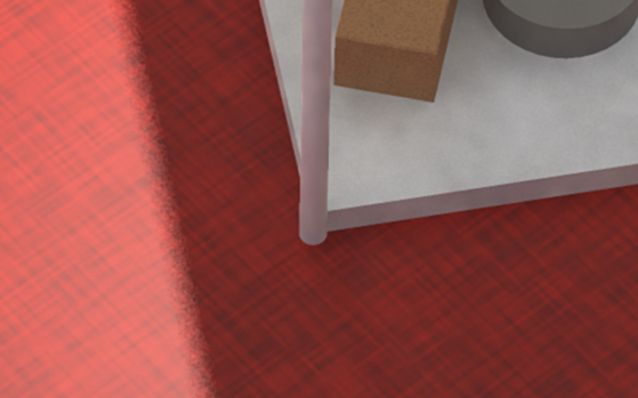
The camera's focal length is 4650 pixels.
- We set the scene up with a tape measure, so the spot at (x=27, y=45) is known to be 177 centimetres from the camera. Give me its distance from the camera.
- 177 centimetres
